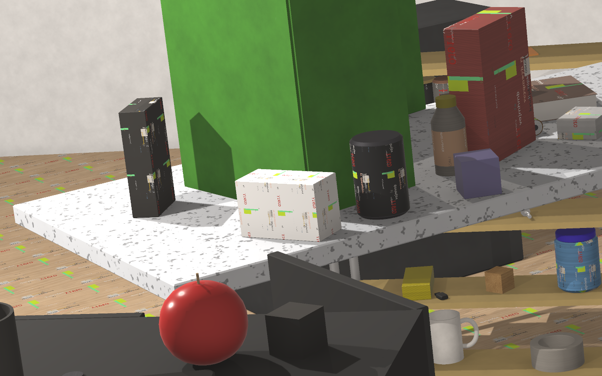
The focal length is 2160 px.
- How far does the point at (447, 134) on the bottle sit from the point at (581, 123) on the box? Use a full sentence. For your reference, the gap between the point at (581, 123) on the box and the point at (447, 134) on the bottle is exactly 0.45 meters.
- Measured in 3D, the distance from the point at (581, 123) on the box to the point at (447, 134) on the bottle is 0.45 meters.
